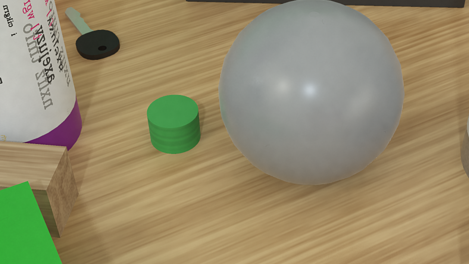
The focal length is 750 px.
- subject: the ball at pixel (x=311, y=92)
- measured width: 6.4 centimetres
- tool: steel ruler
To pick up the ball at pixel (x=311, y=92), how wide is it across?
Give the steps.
Actual size = 6.4 cm (from the question)
So the width is 6.4 cm.
